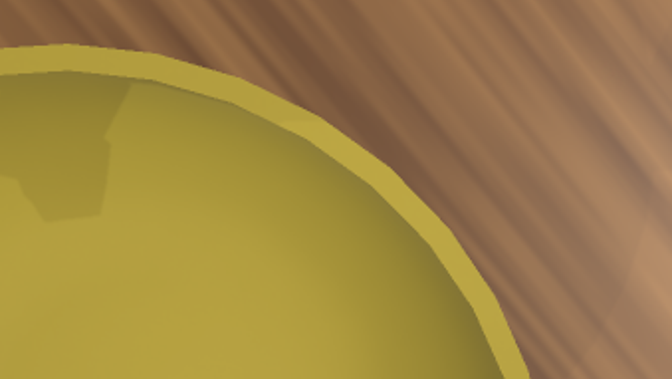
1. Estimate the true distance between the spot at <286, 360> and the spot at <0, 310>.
4.3 cm.
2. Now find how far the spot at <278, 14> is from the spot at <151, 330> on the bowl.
5 cm.
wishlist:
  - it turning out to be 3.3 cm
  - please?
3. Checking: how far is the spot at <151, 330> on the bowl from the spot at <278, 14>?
5 cm.
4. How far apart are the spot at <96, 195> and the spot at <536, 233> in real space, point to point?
6.4 cm.
